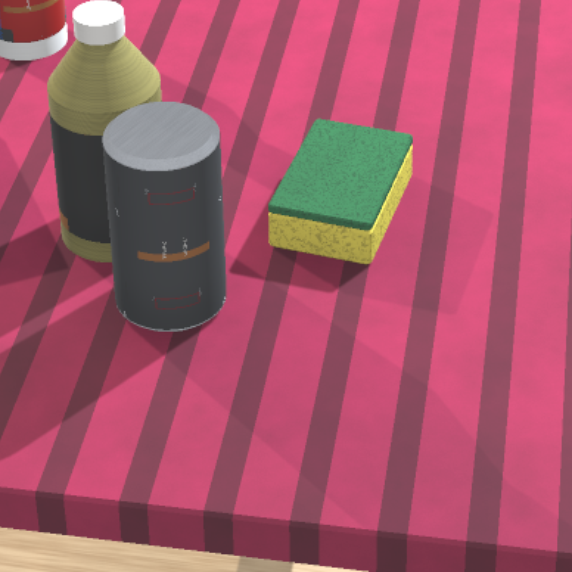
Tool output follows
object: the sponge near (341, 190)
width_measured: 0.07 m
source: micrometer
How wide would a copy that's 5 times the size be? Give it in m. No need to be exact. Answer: 0.35 m
